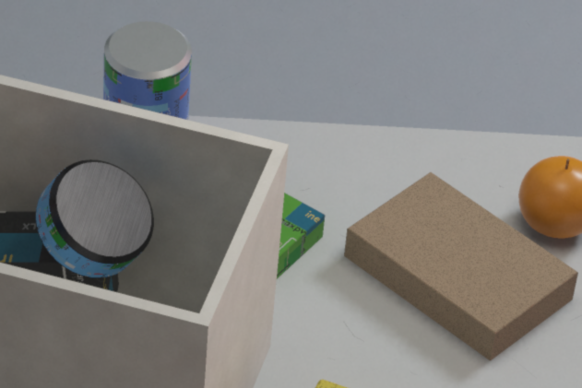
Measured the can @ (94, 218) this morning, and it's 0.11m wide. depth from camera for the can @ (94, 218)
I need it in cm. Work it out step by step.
Physical size = 11.0 cm (given)
Edge pixels: (54, 178), (134, 258)
Apparent size = √((134 - 54)² + (258 - 178)²) = 113 px
Focal length ≈ 2560 px
Distance = focal length · physical size / apparent size = 2560 · 11.0 / 113 = 249.2 cm
